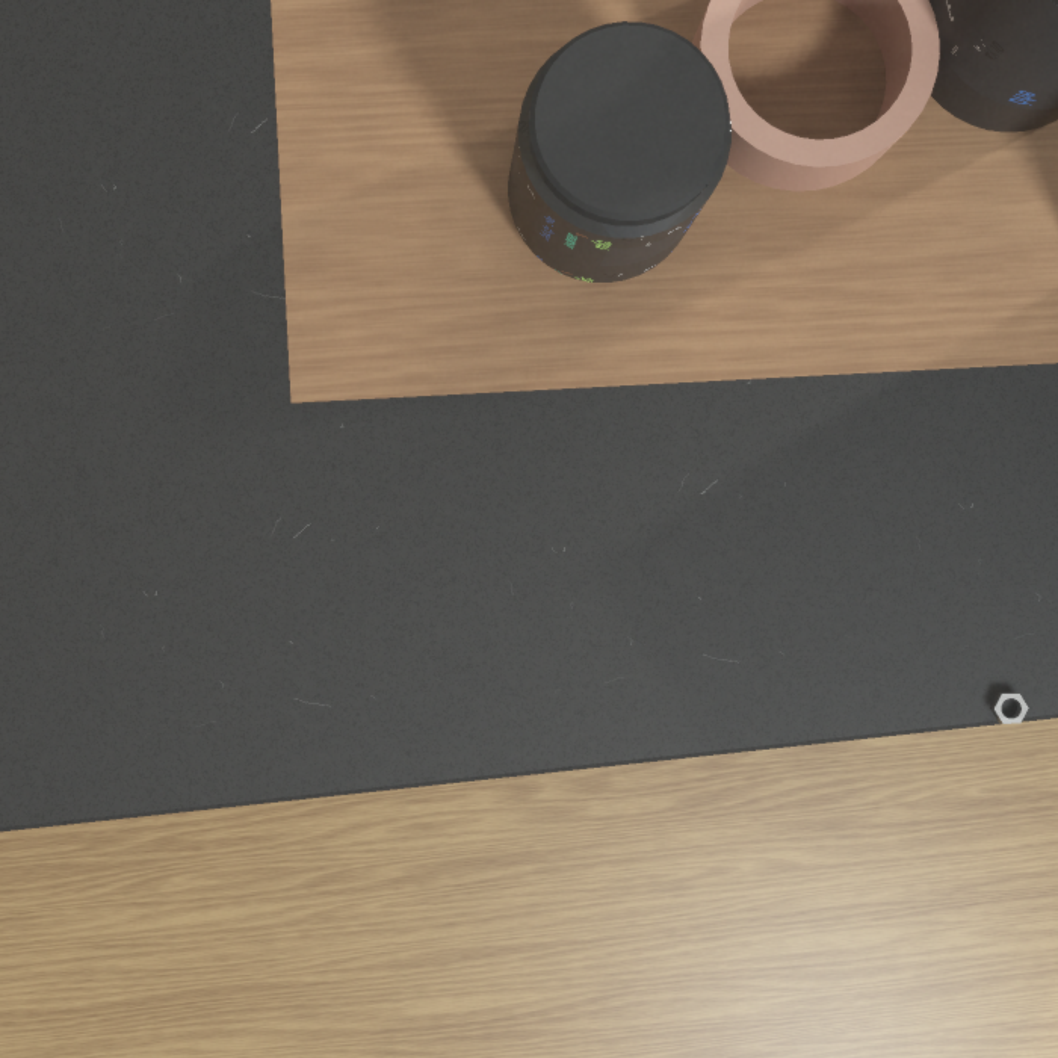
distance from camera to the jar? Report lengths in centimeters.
About 75.4 centimeters from the camera.
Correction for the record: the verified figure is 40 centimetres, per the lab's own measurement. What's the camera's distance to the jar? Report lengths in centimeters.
Using the given value, 40 centimeters.
